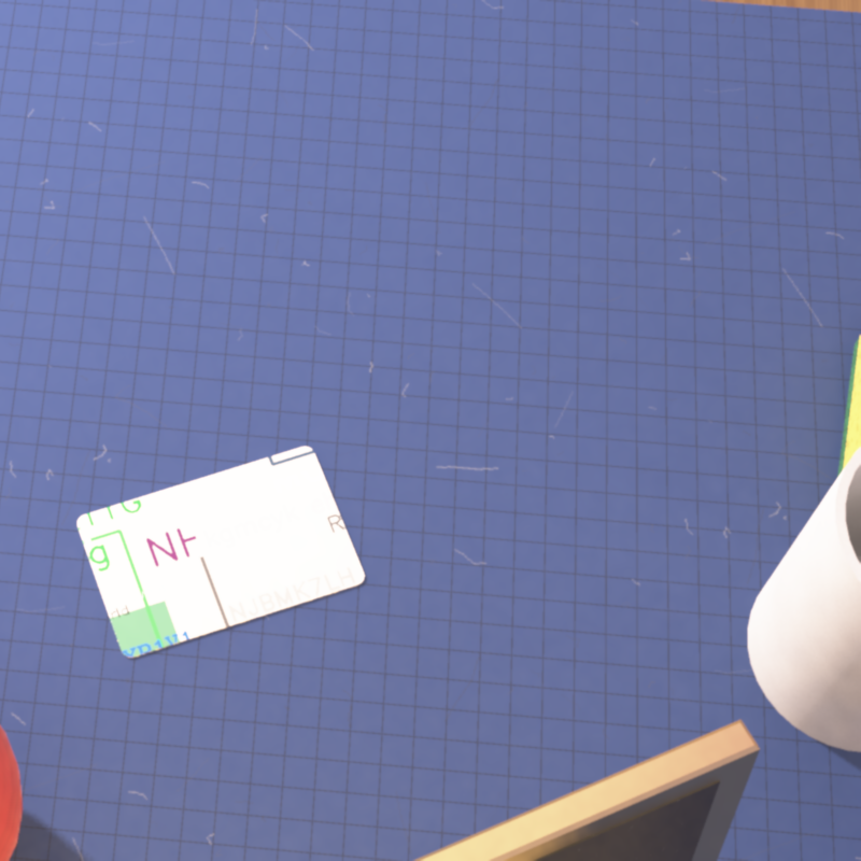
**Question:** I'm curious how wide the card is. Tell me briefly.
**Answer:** The width of the card is 2 inches.

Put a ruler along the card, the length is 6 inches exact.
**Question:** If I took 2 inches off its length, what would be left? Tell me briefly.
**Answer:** That comes to 4 inches.

